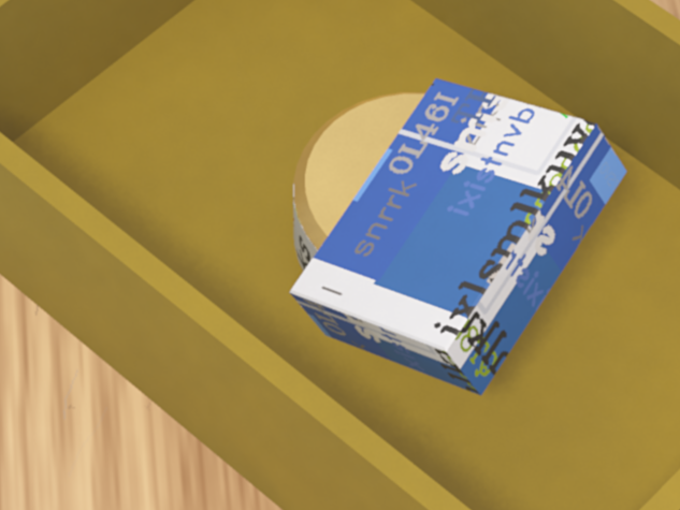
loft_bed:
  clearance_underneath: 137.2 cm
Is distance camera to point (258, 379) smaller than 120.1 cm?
Yes

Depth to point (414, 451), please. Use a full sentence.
Relative to the camera, point (414, 451) sits at a depth of 84.3 cm.

